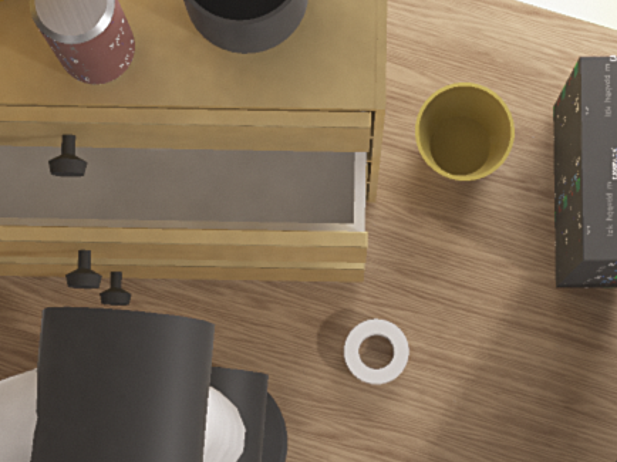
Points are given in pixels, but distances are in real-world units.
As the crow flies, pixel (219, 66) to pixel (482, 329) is 0.5 metres.
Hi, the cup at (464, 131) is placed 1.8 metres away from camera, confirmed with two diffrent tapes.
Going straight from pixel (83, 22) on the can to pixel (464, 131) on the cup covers 0.6 metres.
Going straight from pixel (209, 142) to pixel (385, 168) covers 0.4 metres.
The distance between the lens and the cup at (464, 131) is 1.8 metres.
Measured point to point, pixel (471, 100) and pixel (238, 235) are 0.4 metres apart.
